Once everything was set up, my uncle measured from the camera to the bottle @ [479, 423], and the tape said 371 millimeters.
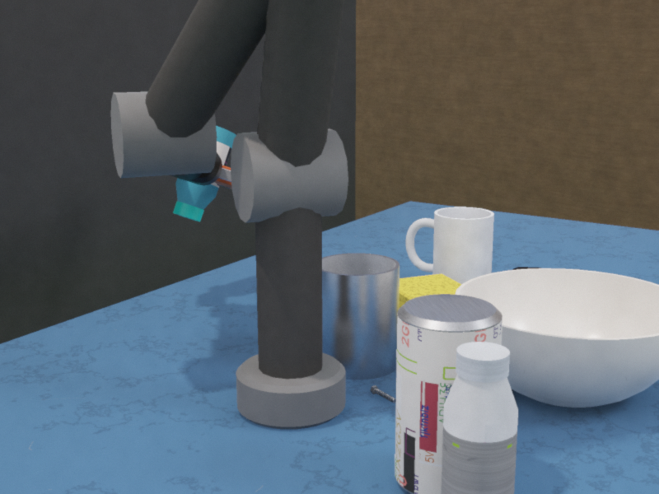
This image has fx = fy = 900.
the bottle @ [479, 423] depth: 371 millimeters
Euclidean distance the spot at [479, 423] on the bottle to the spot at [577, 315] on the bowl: 256 millimeters
